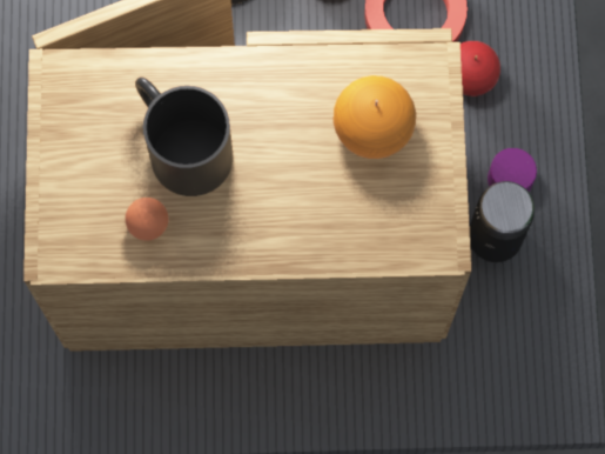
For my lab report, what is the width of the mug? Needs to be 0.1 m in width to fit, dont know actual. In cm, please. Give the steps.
Depth ≈ 169.4 cm
Edge pixels: (146, 140), (229, 126)
Span in pixels = √((229 - 146)² + (140 - 126)²) = 84 px
Focal length ≈ 1830 px
Real span = depth · span in pixels / focal length = 169.4 · 84 / 1830 = 7.8 cm
